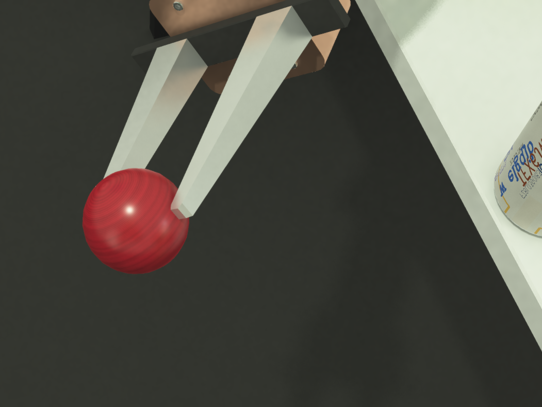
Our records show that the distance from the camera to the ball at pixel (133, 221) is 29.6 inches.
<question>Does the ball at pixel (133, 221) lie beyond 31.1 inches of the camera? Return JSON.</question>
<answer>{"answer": false}</answer>
